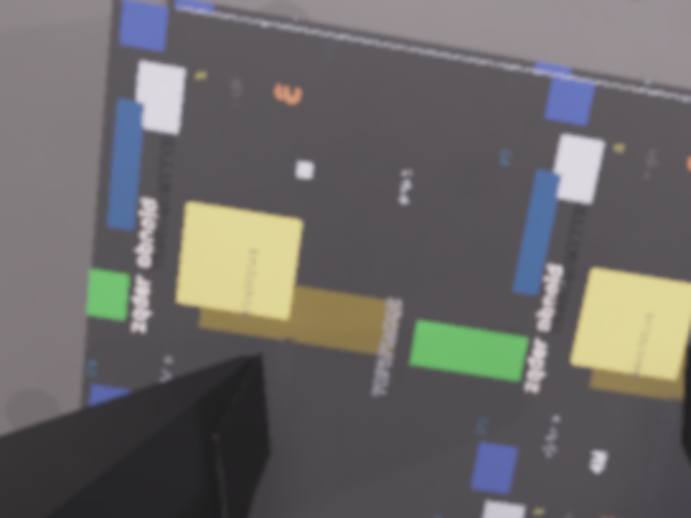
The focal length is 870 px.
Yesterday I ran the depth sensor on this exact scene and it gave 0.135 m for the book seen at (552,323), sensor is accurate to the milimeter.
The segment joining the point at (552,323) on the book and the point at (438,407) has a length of 0.023 m.
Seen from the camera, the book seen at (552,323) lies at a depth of 0.135 m.
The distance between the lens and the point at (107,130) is 0.134 m.
